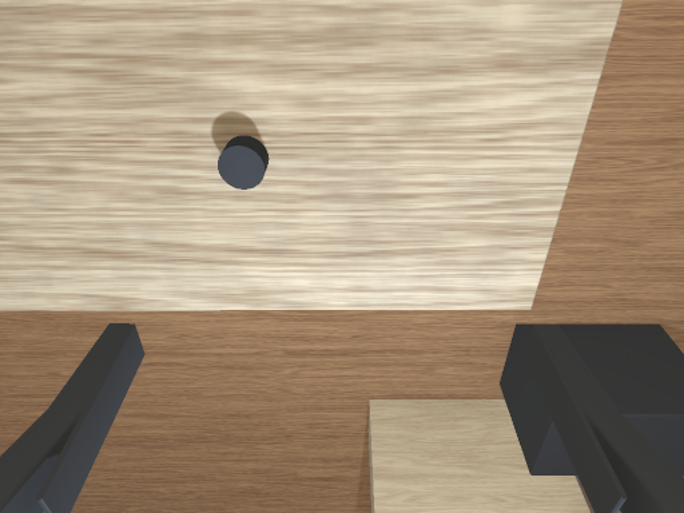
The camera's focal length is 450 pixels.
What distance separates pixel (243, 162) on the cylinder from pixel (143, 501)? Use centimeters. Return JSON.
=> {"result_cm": 244.3}
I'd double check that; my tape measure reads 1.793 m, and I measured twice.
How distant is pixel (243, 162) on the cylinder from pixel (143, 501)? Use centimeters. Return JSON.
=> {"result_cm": 179.3}
